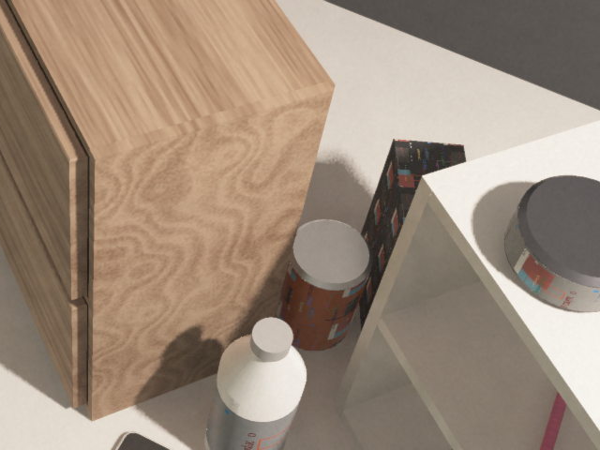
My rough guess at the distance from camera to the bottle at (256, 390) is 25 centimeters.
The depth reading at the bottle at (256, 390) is 79.9 centimeters.
